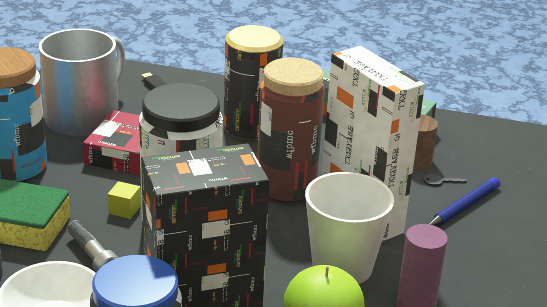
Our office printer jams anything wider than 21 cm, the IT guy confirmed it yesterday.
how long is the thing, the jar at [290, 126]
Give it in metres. The span of the jar at [290, 126] along its longest direction is 0.154 meters.
